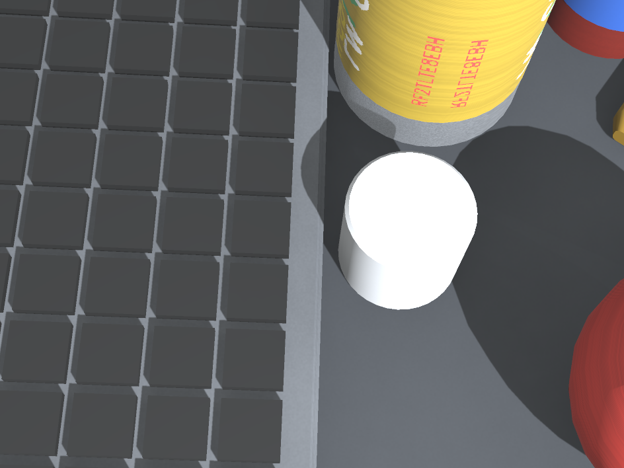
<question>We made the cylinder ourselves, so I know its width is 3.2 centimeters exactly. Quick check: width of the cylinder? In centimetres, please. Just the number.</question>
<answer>3.2</answer>
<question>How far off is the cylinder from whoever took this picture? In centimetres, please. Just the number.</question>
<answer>23.7</answer>
